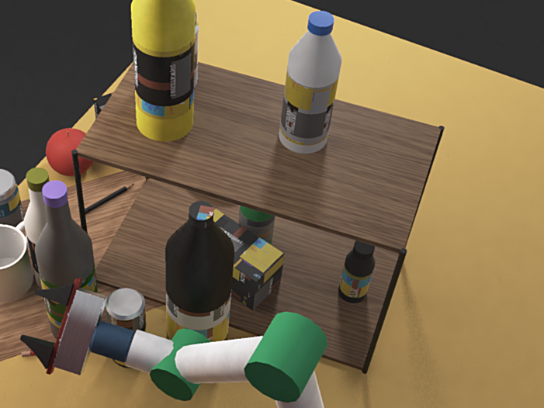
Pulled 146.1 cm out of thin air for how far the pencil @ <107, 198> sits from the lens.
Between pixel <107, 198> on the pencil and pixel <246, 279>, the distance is 30.9 cm.
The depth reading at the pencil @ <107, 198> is 146.9 cm.
